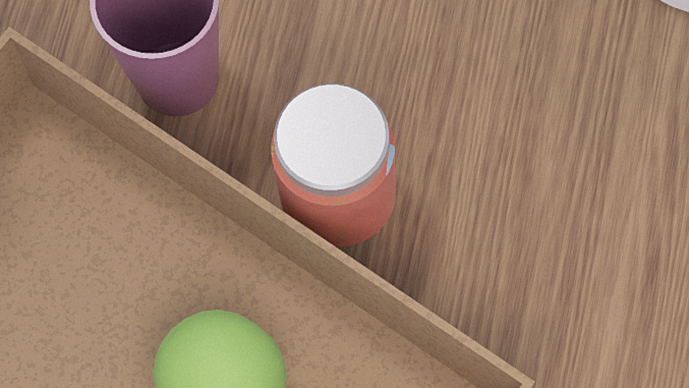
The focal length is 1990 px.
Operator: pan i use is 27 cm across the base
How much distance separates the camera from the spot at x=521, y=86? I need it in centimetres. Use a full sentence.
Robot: The depth of the spot at x=521, y=86 is 126 cm.
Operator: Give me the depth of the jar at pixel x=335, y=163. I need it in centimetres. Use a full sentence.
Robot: Along the camera's viewing axis, the jar at pixel x=335, y=163 is 113.9 cm out.
